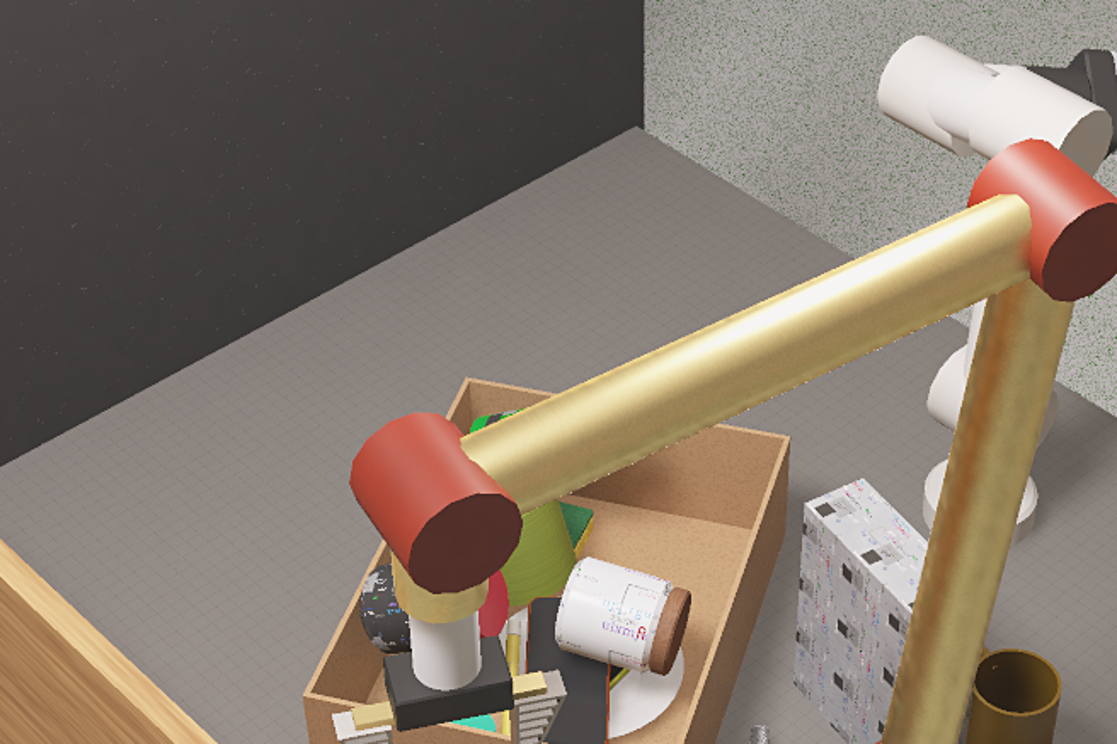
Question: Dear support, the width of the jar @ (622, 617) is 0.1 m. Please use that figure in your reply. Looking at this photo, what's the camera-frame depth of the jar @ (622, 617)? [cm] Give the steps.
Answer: True size ~ 10.0 cm, as given
Edge pixels: (563, 599), (682, 635)
Apparent size = sqrt((682 - 563)**2 + (635 - 599)**2) = 124 px
Focal length ~ 2390 px
Depth = focal length * true size / apparent size = 2390 * 10.0 / 124 = 192.7 cm
